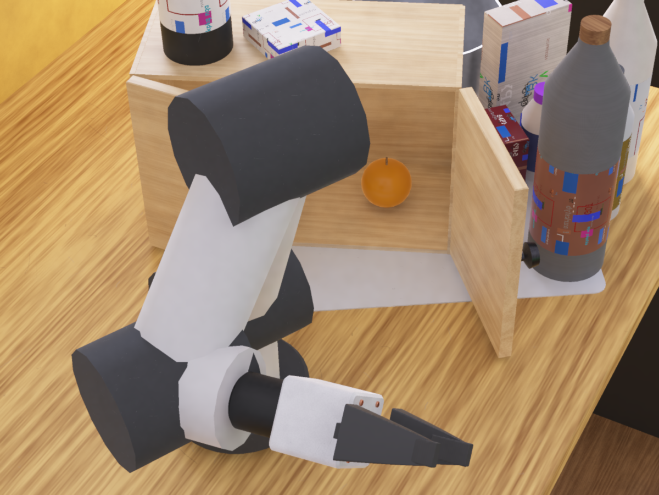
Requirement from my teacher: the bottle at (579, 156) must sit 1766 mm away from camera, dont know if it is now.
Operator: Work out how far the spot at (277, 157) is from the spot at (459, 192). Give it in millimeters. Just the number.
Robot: 482
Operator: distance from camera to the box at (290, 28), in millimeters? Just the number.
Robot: 1405
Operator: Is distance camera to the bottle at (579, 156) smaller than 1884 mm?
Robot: yes
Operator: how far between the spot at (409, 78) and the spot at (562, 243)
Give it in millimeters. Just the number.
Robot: 251
